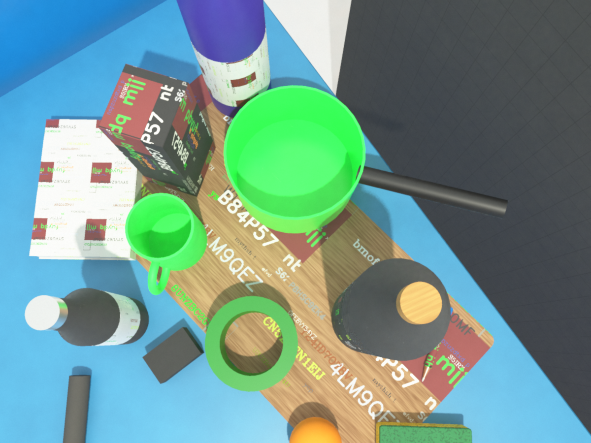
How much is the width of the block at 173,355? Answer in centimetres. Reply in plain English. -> Looks like 4.1 cm.
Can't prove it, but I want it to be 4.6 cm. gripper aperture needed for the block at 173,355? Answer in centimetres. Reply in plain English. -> Something like 4.1 cm.
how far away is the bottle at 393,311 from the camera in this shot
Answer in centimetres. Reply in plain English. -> I'd estimate 40.4 cm.
